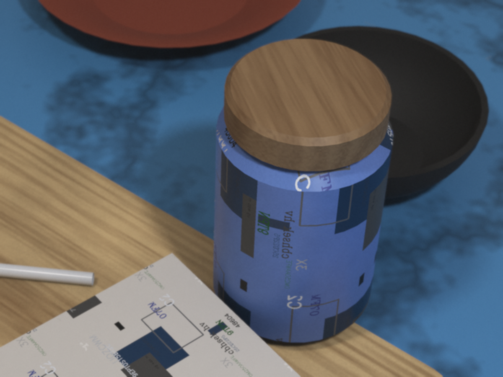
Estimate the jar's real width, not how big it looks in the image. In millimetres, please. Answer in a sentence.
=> Edge to edge, the jar spans 60 millimetres.
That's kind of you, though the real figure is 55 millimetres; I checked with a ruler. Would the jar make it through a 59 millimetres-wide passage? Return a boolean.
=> true
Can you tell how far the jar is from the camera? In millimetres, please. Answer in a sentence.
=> Seen from the camera, the jar lies at a depth of 396 millimetres.
